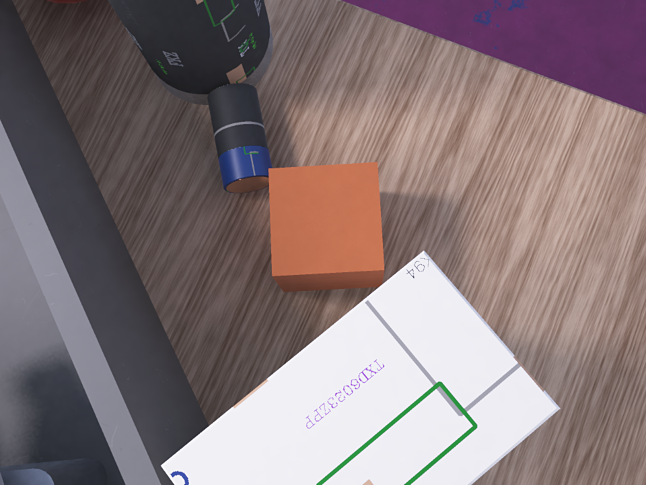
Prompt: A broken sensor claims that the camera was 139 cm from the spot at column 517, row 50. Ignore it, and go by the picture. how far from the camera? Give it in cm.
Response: Its depth is about 123.8 cm.

